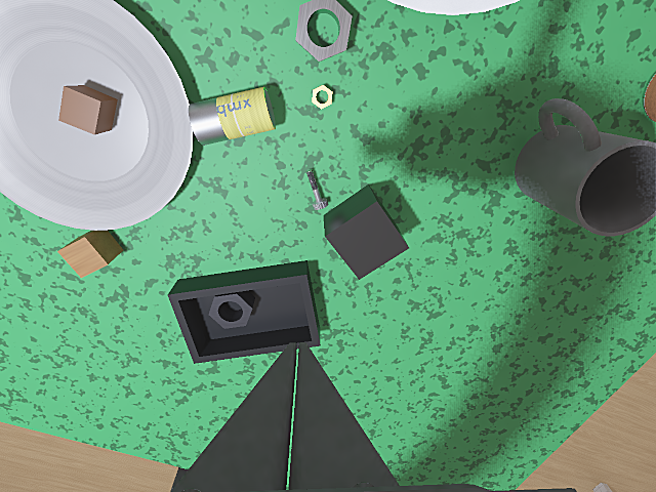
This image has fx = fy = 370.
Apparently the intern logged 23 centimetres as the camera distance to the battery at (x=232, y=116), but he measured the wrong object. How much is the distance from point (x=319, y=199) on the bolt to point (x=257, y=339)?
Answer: 16.7 centimetres
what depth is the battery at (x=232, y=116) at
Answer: 28.5 centimetres
